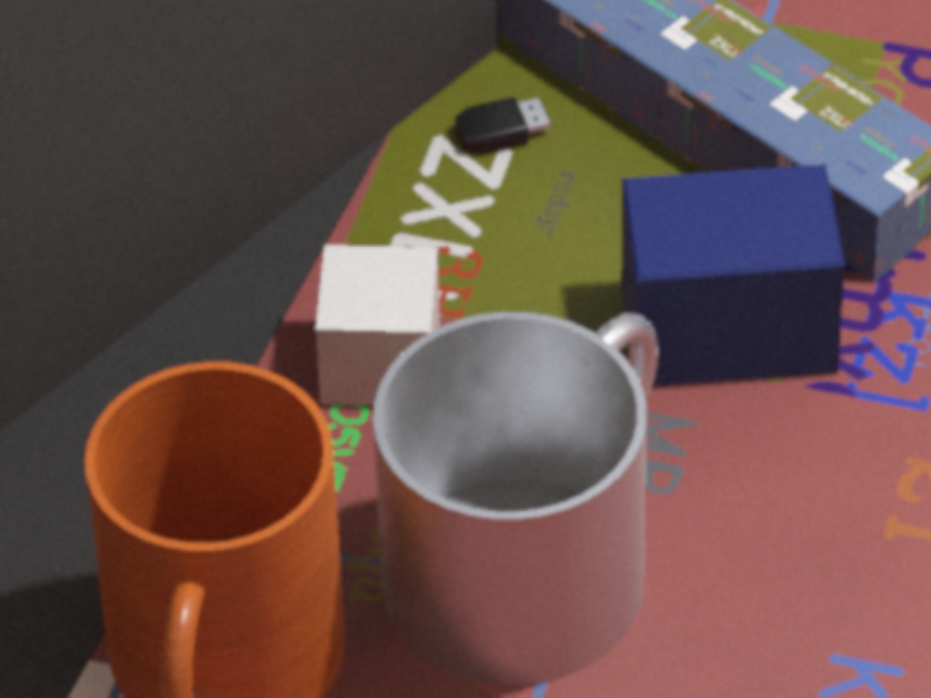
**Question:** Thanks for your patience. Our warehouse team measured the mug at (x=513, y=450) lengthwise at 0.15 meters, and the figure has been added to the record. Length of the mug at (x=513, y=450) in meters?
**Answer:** 0.15

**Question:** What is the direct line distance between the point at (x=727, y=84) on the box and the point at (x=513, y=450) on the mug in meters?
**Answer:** 0.22

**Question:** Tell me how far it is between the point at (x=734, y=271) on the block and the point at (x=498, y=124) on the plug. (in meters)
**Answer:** 0.19

